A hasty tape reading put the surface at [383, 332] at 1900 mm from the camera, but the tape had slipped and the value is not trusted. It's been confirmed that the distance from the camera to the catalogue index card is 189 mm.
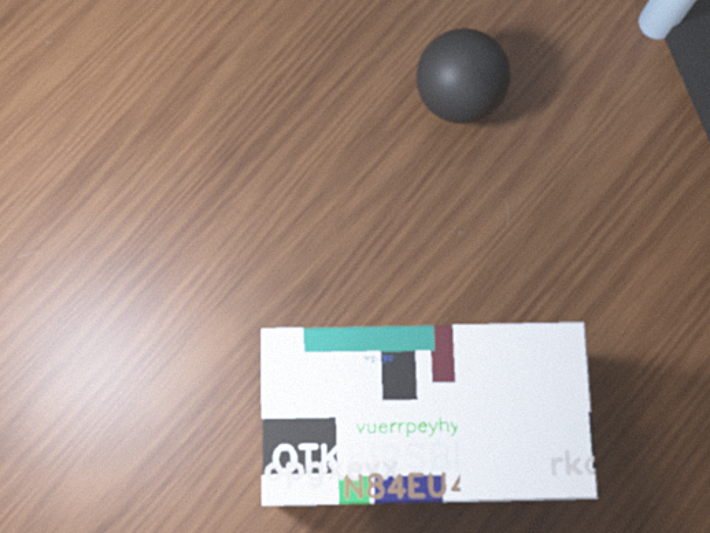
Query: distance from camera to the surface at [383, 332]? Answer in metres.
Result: 0.379
